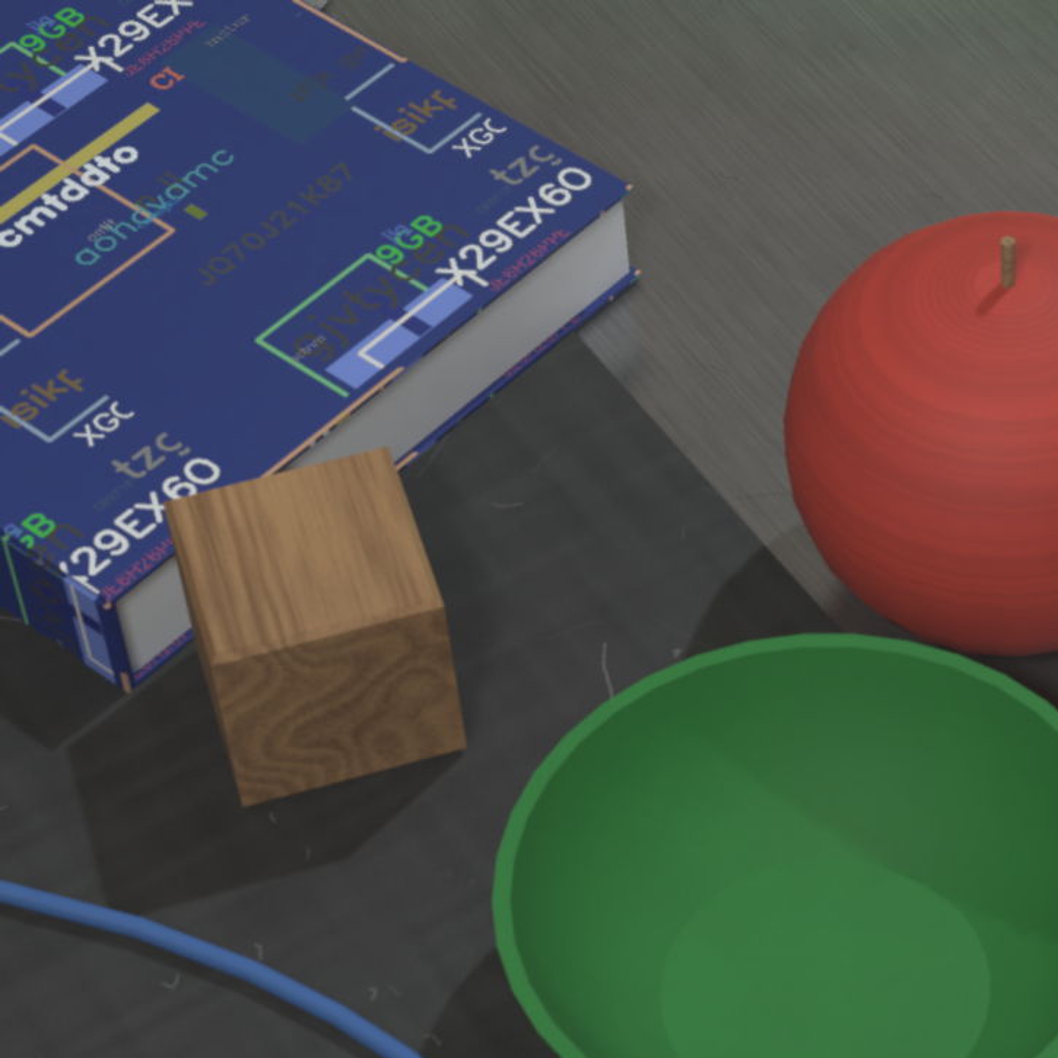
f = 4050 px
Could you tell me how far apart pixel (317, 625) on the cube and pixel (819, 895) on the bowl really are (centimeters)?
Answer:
approximately 10.1 centimeters
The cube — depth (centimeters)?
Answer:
approximately 71.3 centimeters
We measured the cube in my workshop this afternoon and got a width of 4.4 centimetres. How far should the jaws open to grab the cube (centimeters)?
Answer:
4.4 centimeters
